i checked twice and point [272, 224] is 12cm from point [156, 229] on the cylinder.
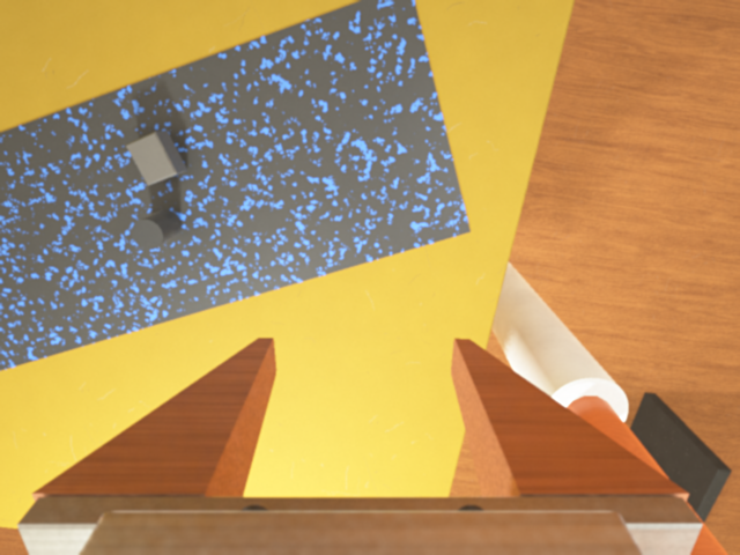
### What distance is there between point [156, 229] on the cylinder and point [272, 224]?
12cm

